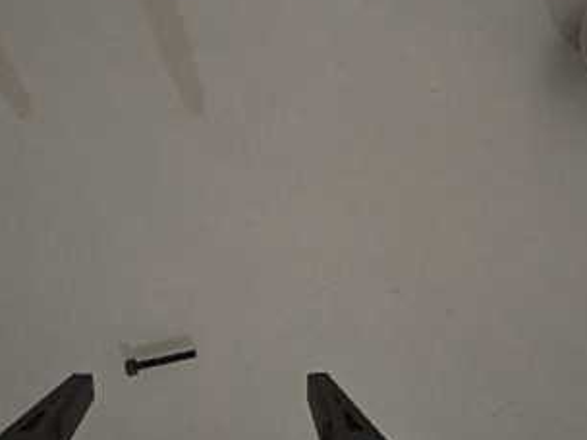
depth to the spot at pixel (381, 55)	6.8 inches
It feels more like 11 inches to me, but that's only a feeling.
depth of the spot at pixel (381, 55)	6.8 inches
